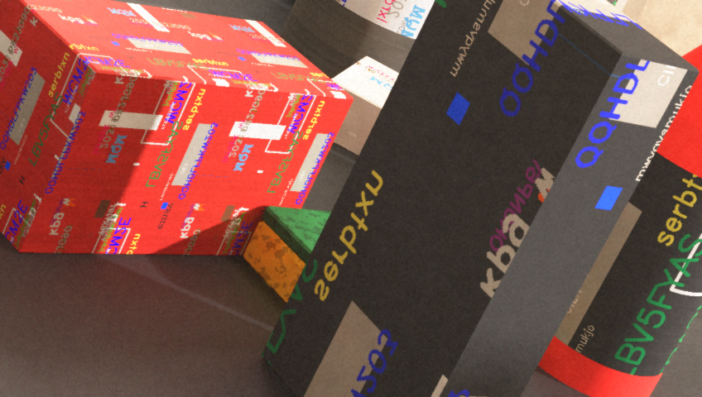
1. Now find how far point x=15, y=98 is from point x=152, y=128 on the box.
50 mm
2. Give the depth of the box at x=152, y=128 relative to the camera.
678 mm
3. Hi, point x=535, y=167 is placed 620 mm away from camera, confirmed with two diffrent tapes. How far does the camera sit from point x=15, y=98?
709 mm
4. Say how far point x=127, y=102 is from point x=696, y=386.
332 mm
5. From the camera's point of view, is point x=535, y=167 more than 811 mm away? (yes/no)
no
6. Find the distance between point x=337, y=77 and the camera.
962 mm
